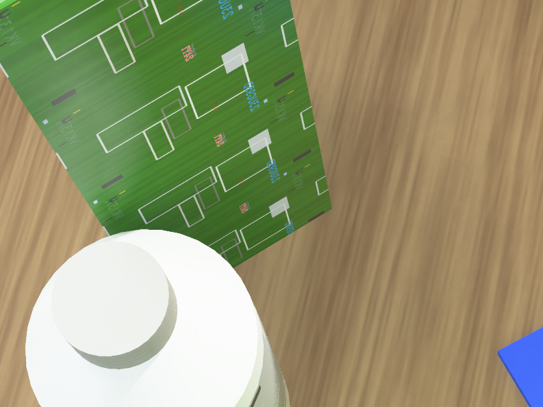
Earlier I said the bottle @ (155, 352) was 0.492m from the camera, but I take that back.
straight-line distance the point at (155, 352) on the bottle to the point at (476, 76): 0.198m
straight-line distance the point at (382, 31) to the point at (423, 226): 0.076m
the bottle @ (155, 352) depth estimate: 0.37m
